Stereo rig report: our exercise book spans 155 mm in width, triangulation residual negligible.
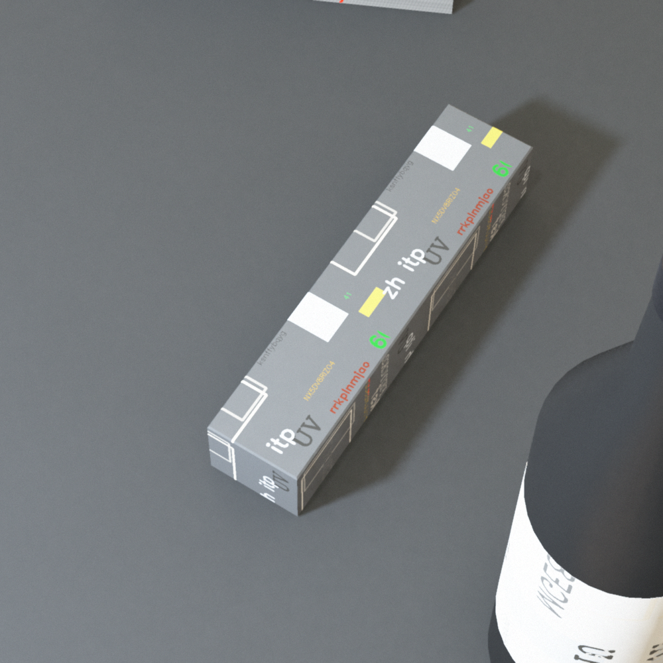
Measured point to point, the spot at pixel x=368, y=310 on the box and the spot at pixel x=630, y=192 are 156 mm apart.
